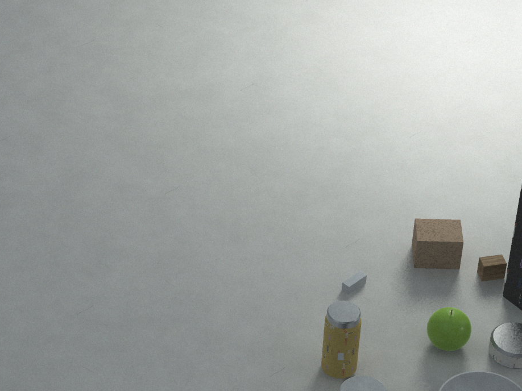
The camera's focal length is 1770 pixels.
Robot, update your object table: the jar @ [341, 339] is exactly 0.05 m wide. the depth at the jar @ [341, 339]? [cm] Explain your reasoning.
True size = 5.0 cm, as given
Edges: (323, 337), (358, 341)
Size in pixels = √((358 − 323)² + (341 − 337)²) = 35 px
Depth = focal length × true size / size in pixels = 1770 × 5.0 / 35 = 252.9 cm
